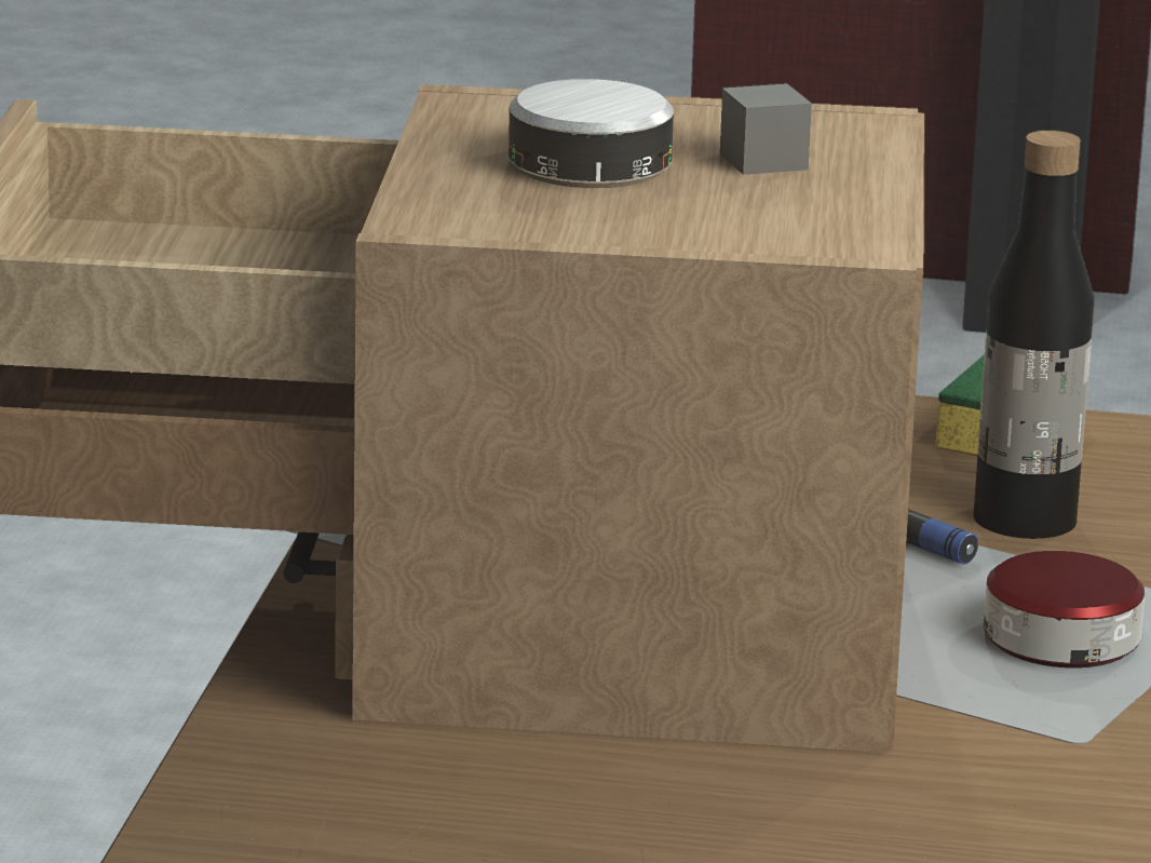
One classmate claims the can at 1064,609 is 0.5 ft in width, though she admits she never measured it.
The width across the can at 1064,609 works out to 0.3 ft.
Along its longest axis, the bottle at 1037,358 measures 0.8 ft.
